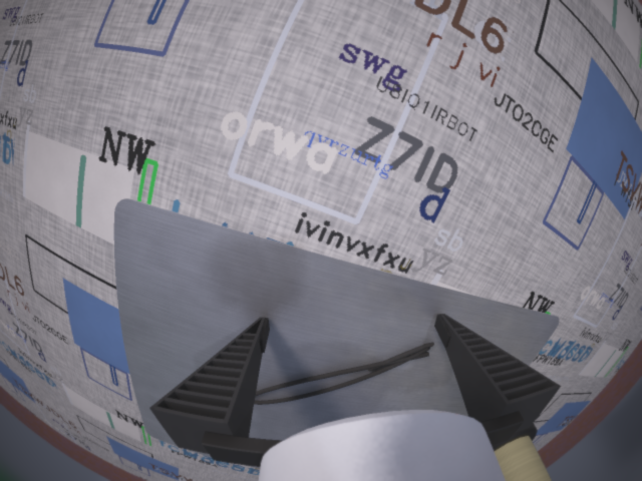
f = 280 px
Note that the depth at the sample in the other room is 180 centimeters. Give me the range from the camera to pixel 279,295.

14.6 centimeters

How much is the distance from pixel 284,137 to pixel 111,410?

32 centimeters

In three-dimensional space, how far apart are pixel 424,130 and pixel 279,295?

10.9 centimeters

